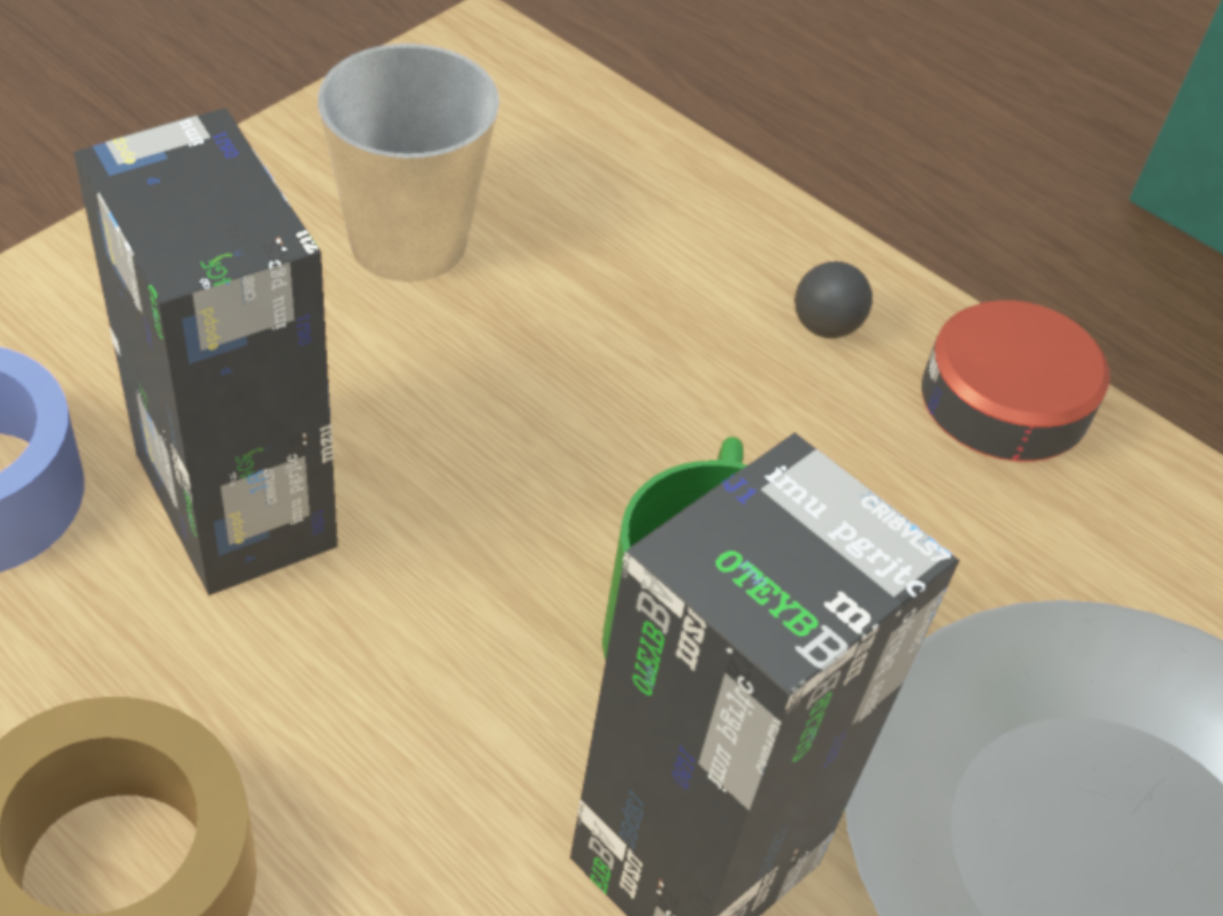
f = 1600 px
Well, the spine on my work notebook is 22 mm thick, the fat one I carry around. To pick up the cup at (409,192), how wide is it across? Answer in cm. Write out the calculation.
Depth ≈ 80.3 cm
Edges: (326, 143), (482, 179)
Apparent span = √((482 - 326)² + (179 - 143)²) = 160 px
True span = depth × apparent span / focal length = 80.3 × 160 / 1600 = 8.0 cm
